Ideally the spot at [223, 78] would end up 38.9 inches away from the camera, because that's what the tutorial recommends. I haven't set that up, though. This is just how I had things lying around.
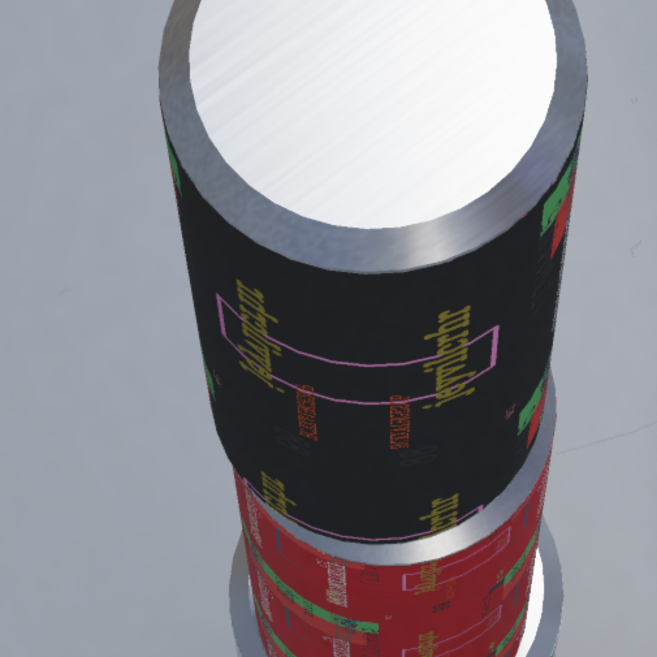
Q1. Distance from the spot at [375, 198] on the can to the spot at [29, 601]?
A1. The spot at [375, 198] on the can and the spot at [29, 601] are 15.8 inches apart.

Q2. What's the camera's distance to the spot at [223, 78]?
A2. The depth at the spot at [223, 78] is 16.5 inches.

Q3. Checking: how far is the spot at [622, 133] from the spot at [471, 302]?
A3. Taking depth into account, the spot at [622, 133] and the spot at [471, 302] are 16 inches apart.

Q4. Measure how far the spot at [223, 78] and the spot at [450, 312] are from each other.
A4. A string stretched from the spot at [223, 78] to the spot at [450, 312] would measure 1.7 inches.

